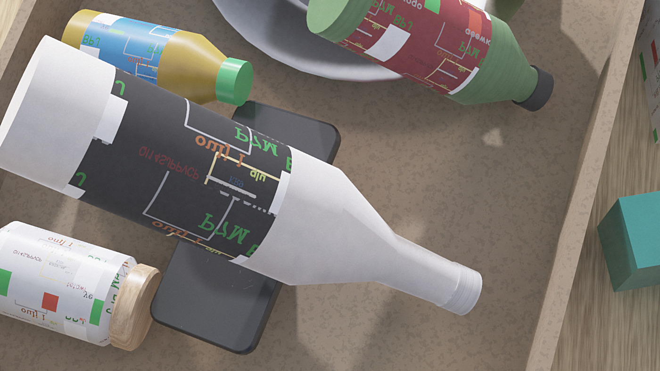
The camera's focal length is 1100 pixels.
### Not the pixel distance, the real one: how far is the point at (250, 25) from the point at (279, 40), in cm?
Looks like 2.4 centimeters.

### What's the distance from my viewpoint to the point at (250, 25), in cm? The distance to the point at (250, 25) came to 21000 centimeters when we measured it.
21000 centimeters can't be right. It looks like about 79.2 centimeters.

